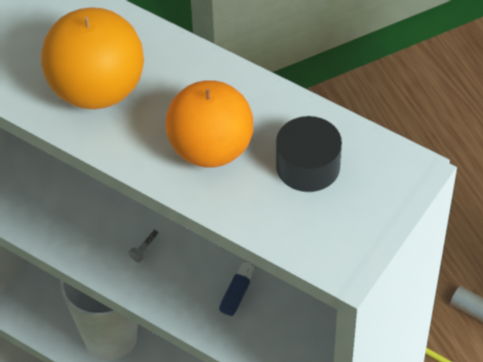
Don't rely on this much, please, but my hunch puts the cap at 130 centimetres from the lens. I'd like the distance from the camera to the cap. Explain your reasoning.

Actual span ≈ 4.9 cm
Opposite edges: (276, 154), (340, 154)
Span in pixels = 340 - 276 = 64 px
Focal length ≈ 1500 px
Depth = focal length × actual span / span in pixels = 1500 × 4.9 / 64 = 114.8 cm
